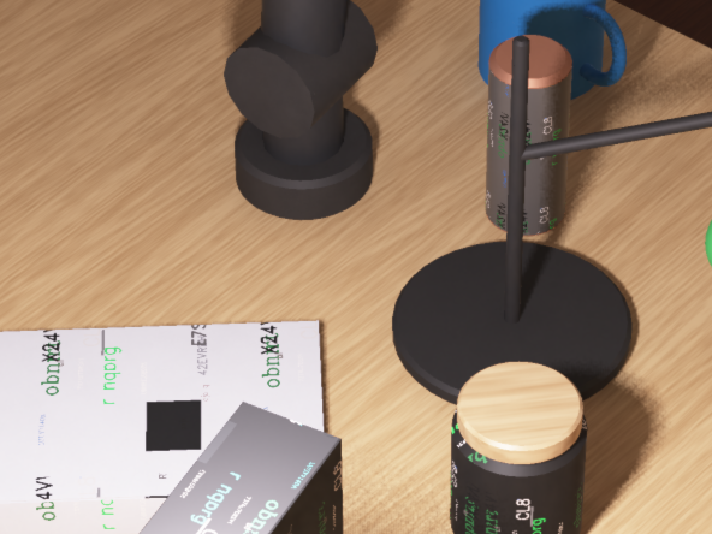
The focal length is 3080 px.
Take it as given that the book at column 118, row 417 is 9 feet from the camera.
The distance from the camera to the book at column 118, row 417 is 9 feet.
